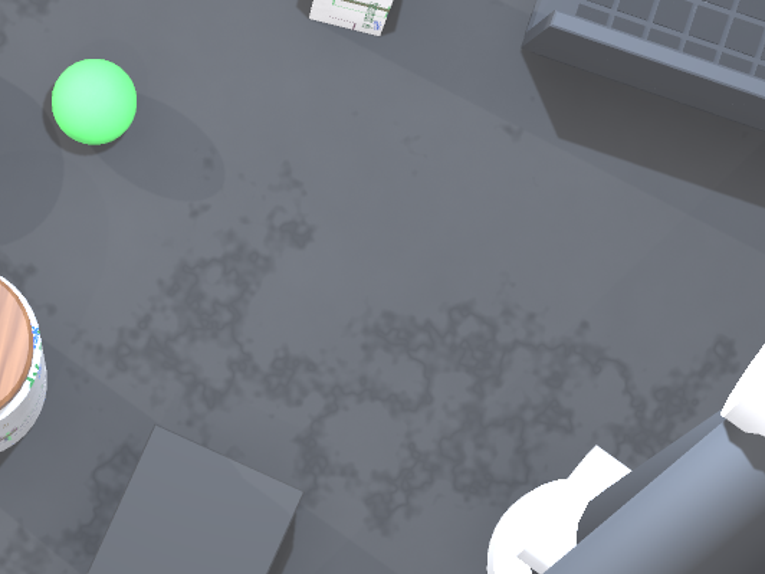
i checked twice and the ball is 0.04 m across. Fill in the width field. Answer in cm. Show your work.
Real size = 4.0 cm (as stated)
No estimate is needed, so the answer is 4.0 cm.
